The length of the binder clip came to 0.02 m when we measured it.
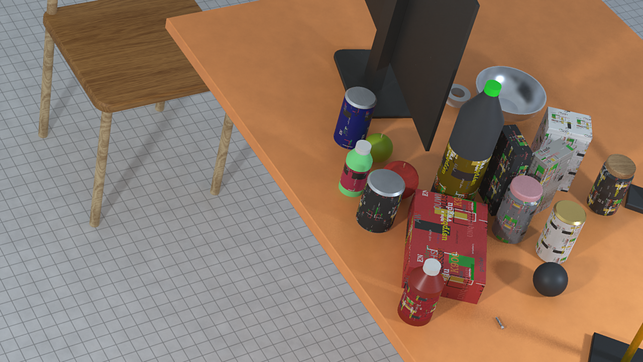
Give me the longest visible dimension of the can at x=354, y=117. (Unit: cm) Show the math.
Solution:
Distance from the camera: about 268.8 cm
Endpoints: (346, 149), (363, 87)
Apparent size = sqrt((363 - 346)^2 + (149 - 87)^2) = 64 px
Focal length: about 1320 px
Real size = distance from the camera * apparent size / focal length = 268.8 * 64 / 1320 = 13.0 cm
